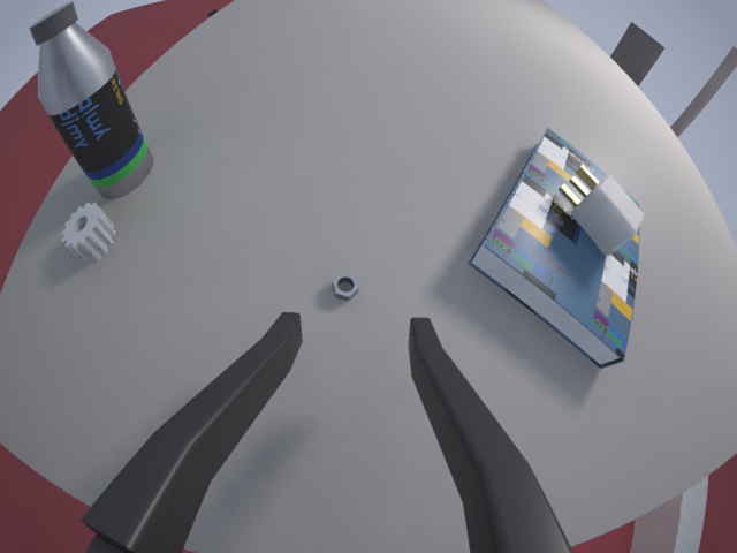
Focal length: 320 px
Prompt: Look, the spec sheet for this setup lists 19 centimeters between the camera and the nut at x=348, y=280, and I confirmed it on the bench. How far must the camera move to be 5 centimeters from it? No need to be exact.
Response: 14 centimeters

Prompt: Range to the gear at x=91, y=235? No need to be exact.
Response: ~16 centimeters

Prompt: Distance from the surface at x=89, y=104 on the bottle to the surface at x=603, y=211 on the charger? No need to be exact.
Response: ~36 centimeters

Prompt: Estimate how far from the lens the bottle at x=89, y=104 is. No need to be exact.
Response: ~12 centimeters

